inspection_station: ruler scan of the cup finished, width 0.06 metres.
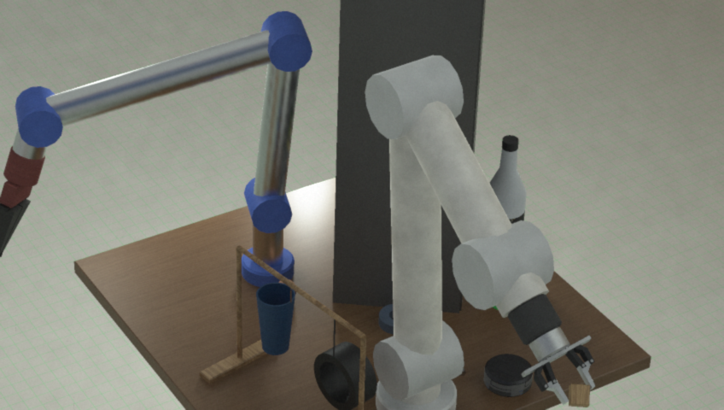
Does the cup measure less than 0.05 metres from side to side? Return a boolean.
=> False
